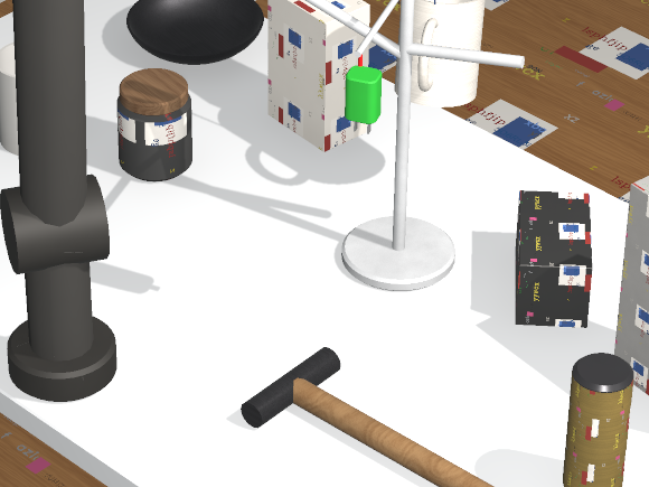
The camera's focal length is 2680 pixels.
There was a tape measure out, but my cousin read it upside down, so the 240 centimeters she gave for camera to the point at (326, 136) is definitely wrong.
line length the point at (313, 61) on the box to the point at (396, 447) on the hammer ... 53 centimeters.
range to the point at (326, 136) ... 282 centimeters.
